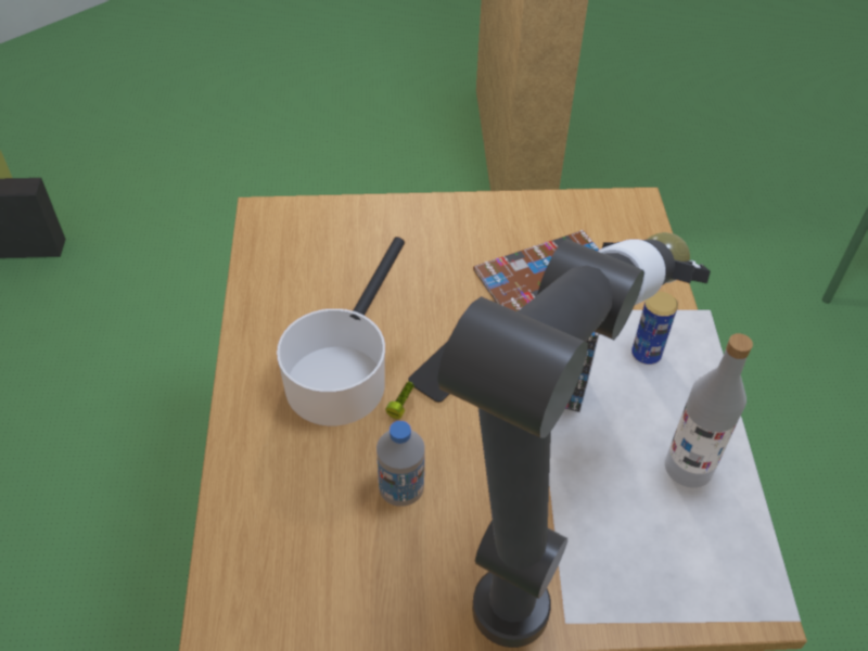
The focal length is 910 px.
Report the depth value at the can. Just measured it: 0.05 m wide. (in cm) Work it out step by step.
Physical span = 5.0 cm, as given
Endpoints: (639, 323), (670, 332)
Apparent span = √((670 − 639)² + (332 − 323)²) = 32 px
Distance from the camera = focal length × physical span / apparent span = 910 × 5.0 / 32 = 142.2 cm
